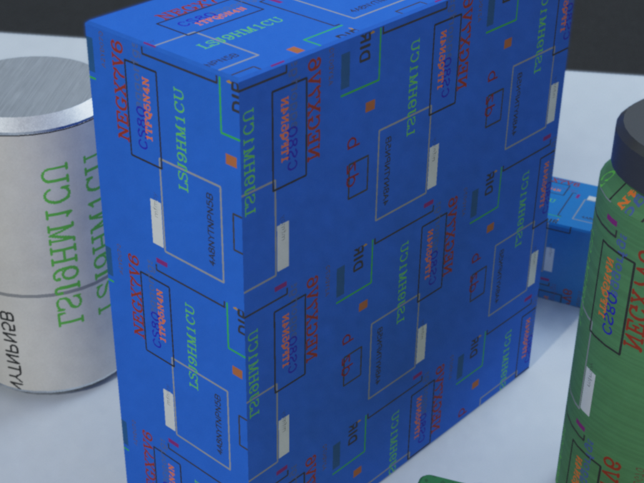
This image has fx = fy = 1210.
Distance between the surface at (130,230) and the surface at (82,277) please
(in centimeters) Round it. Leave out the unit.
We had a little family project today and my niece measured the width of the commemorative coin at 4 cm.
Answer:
10
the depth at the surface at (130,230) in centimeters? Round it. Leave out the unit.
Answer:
37
